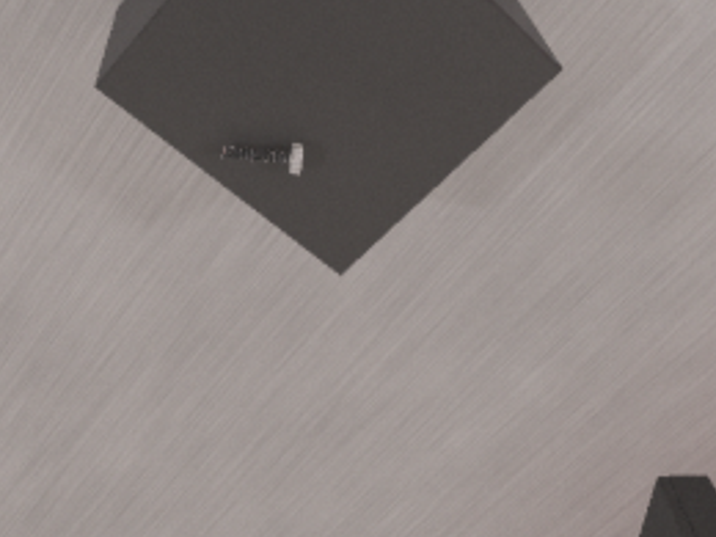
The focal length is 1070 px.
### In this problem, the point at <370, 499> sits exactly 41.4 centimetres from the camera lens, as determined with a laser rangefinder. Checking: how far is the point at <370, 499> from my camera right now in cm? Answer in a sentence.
Measured from the camera, the point at <370, 499> is 41.4 cm away.

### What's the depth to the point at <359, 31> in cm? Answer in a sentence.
The distance from the camera to the point at <359, 31> is 25.4 cm.

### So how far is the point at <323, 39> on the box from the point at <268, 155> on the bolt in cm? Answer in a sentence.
As the crow flies, the point at <323, 39> on the box to the point at <268, 155> on the bolt is 3.1 cm.

